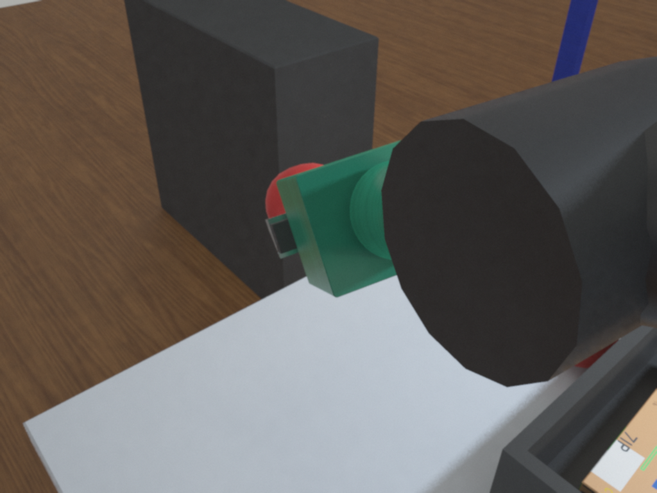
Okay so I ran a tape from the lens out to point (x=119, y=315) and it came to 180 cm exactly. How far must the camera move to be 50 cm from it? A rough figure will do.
130 cm
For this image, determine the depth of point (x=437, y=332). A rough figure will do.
about 17 cm
